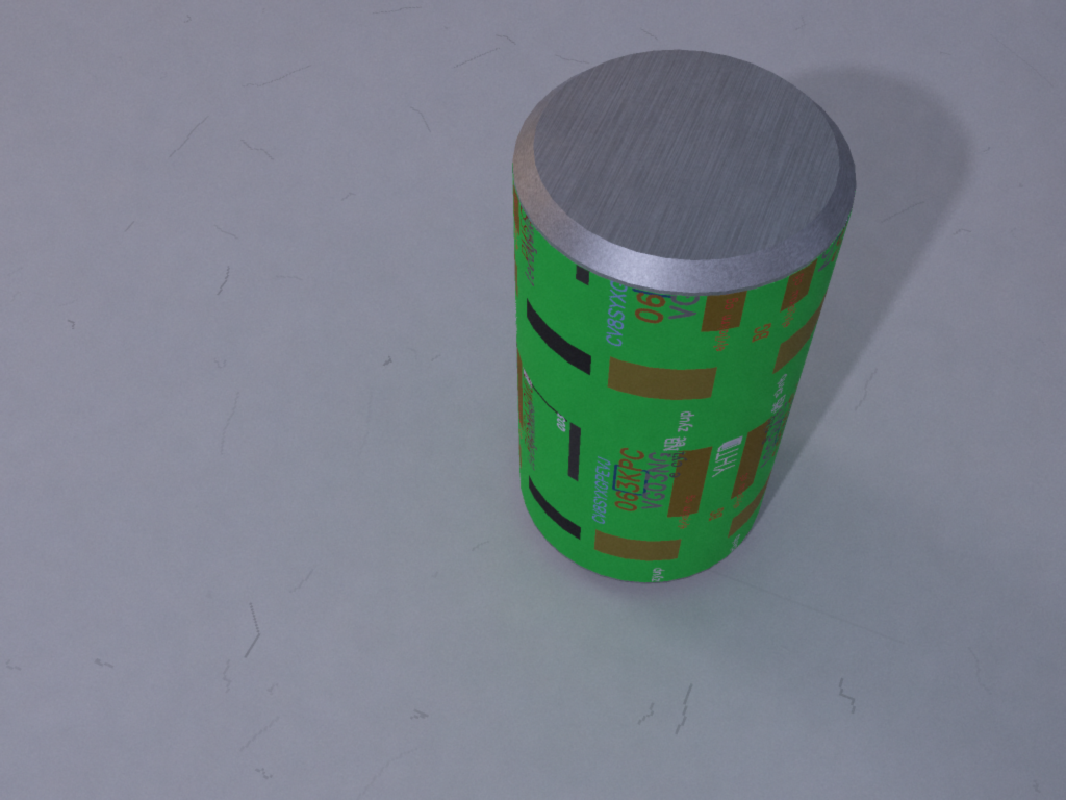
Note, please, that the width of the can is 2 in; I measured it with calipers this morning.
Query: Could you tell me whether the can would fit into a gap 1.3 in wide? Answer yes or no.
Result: No.
